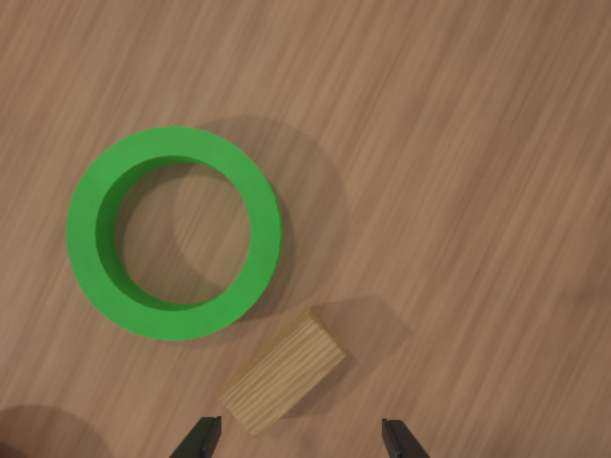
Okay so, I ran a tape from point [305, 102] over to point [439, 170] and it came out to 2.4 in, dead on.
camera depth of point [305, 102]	7.9 in
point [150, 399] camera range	7.9 in
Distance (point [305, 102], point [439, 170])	2.4 in
